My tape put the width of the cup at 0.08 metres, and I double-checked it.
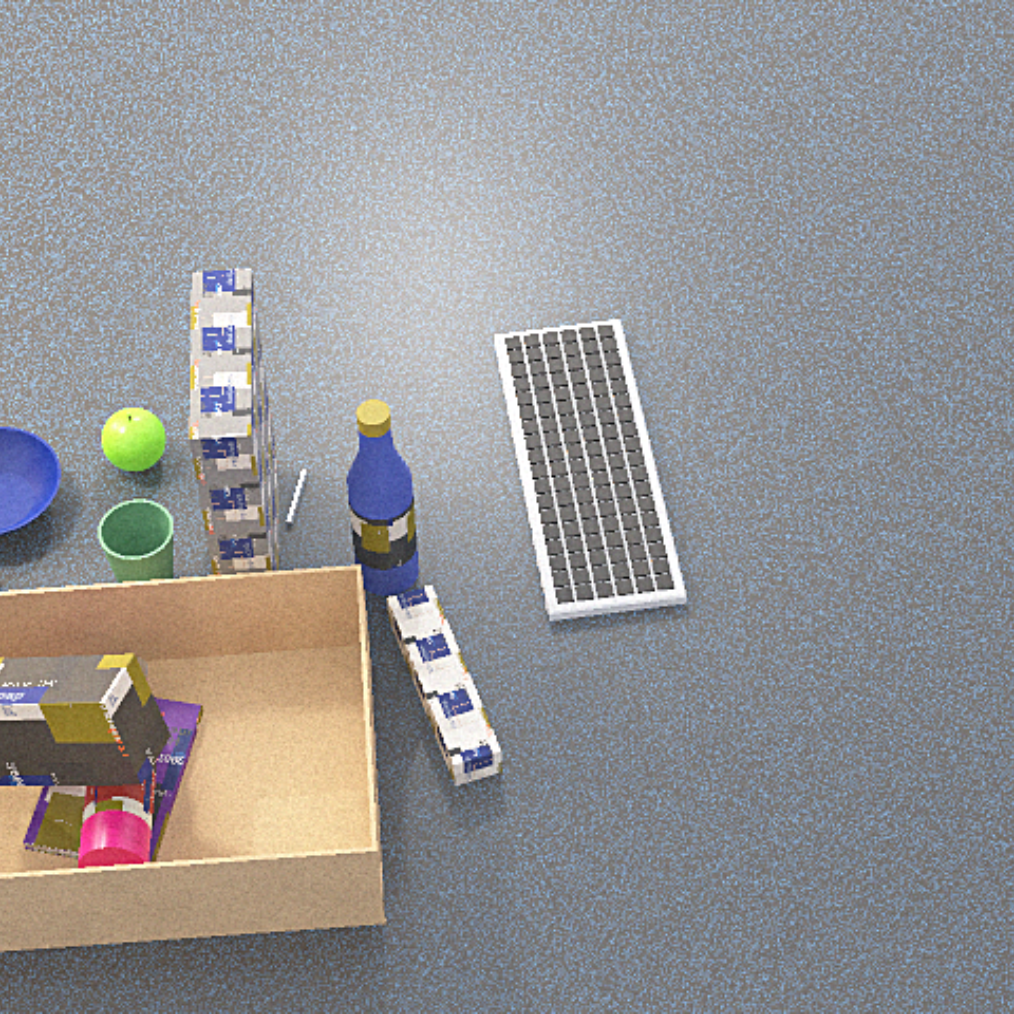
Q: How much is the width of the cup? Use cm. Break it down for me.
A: Physical size ≈ 8.0 cm (as stated)
There's nothing to calculate: the width is 8.0 cm.
